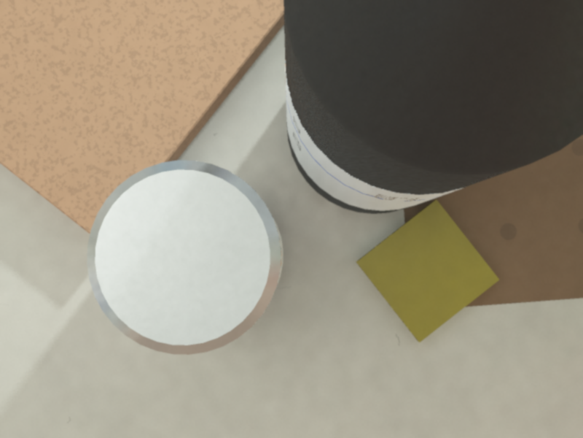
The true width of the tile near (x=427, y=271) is 5 cm.
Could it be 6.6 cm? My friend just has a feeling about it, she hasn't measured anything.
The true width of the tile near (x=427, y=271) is 5 cm.
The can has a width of 7.3 cm.
